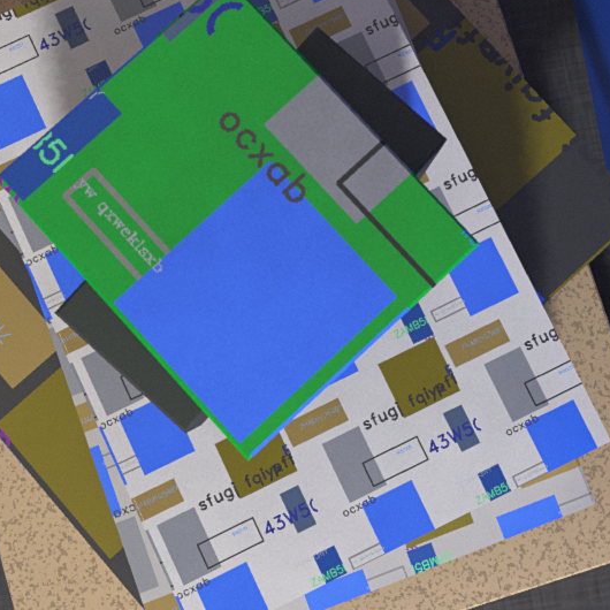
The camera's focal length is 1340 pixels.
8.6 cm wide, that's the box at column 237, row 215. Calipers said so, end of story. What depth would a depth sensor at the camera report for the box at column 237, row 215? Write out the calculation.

Actual size ≈ 8.6 cm (given)
Edge pixels: (113, 74), (363, 352)
Apparent size = sqrt((363 - 113)^2 + (352 - 74)^2) = 374 px
Depth = focal length * actual size / apparent size = 1340 * 8.6 / 374 = 30.8 cm
